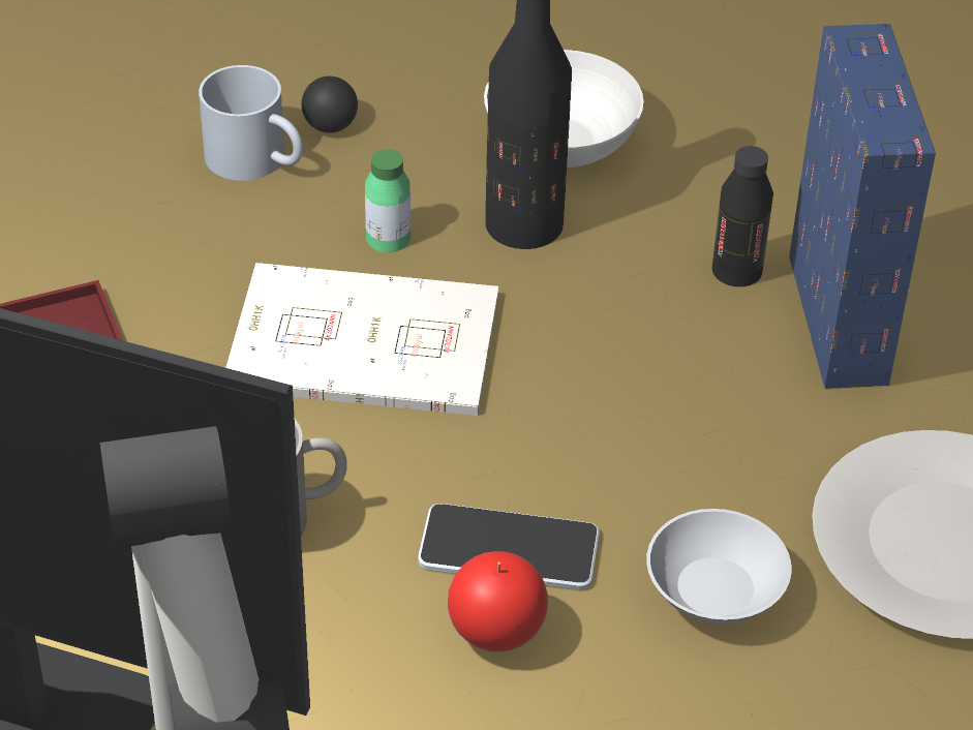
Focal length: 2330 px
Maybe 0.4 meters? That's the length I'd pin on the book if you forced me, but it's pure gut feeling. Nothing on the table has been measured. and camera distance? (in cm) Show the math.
Real span ≈ 23.1 cm
Opposite edges: (238, 325), (488, 351)
Span in the image = √((488 - 238)² + (351 - 325)²) = 251 px
Depth = focal length × real span / span in the image = 2330 × 23.1 / 251 = 214.4 cm
